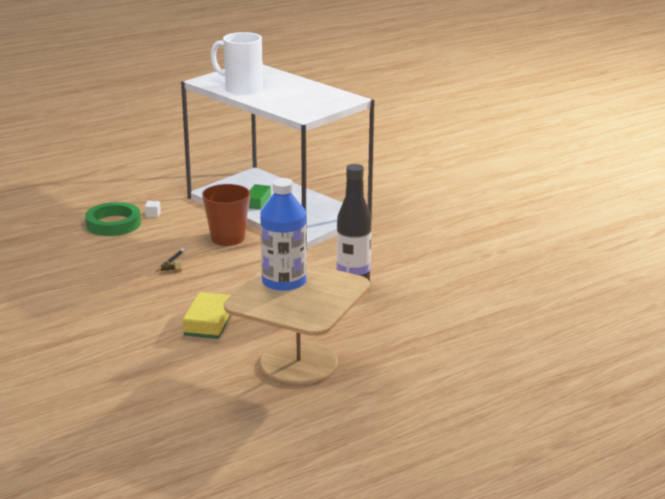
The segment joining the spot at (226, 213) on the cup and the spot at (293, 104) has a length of 0.8 ft.
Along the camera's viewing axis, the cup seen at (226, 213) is 6.9 ft out.
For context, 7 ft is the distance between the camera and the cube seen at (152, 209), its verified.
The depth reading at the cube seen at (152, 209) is 7 ft.
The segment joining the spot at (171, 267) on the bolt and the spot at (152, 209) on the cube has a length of 0.7 ft.
